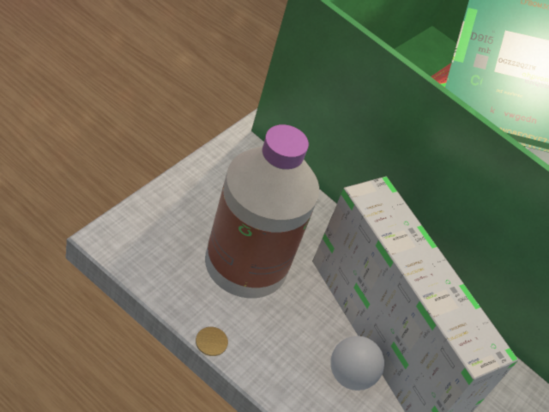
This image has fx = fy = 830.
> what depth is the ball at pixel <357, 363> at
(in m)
0.601 m
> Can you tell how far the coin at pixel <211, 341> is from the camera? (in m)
0.626 m
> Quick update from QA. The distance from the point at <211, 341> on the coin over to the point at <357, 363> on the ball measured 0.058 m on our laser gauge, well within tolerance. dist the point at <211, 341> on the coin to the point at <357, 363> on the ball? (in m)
0.058 m
